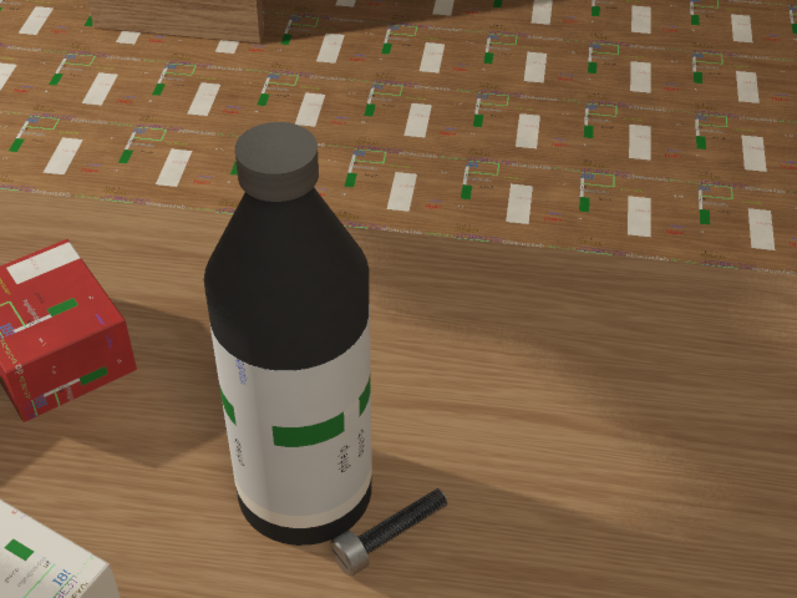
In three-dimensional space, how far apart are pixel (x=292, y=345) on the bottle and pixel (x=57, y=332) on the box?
19.3 cm

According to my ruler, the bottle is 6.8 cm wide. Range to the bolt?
58.3 cm

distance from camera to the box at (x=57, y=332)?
63.5 cm

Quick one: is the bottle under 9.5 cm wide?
Yep

